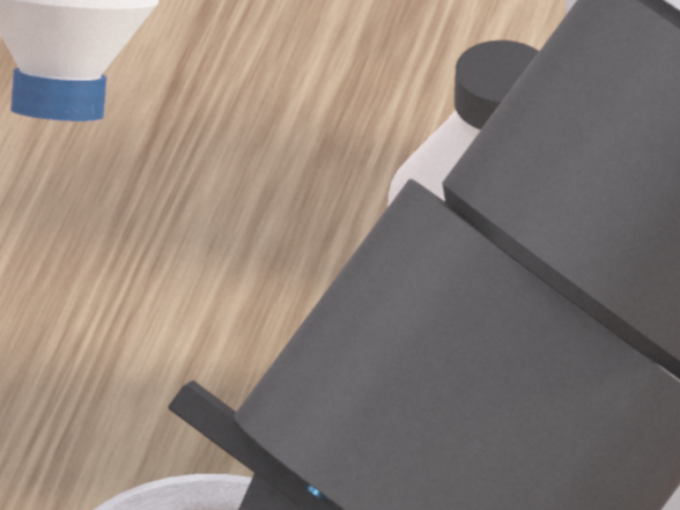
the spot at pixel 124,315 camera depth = 154 cm
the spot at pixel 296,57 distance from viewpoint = 165 cm
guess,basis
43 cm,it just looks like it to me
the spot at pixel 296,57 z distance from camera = 165 cm
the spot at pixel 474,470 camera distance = 86 cm
